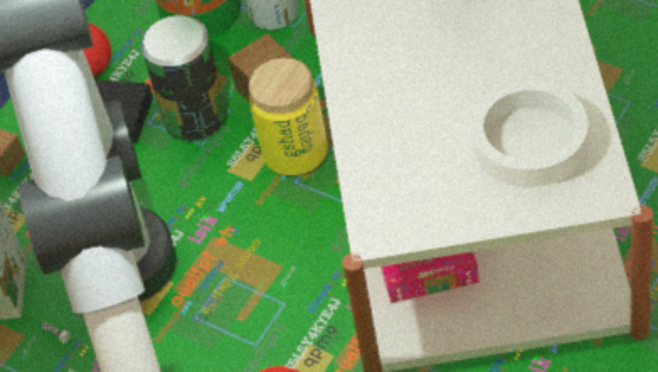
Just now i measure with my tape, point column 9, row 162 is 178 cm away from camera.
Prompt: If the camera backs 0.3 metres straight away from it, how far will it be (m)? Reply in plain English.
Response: Going by the figure you gave, it's 2.08 metres.

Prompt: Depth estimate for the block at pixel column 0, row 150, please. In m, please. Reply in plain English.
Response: Relative to the camera, the block at pixel column 0, row 150 sits at a depth of 1.77 metres.

